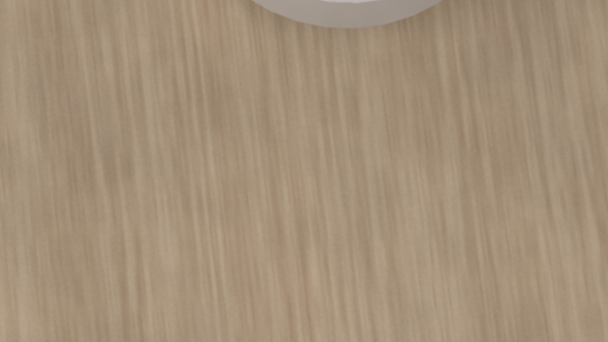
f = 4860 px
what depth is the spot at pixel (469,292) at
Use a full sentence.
The spot at pixel (469,292) is at a depth of 5.7 feet.

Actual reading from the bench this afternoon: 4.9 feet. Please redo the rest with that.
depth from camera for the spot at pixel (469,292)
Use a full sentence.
The camera is separated from the spot at pixel (469,292) by 4.9 feet.

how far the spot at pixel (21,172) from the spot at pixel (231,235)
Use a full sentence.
A string stretched from the spot at pixel (21,172) to the spot at pixel (231,235) would measure 0.2 feet.

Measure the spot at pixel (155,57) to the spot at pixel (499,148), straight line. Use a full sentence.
The distance from the spot at pixel (155,57) to the spot at pixel (499,148) is 0.4 feet.

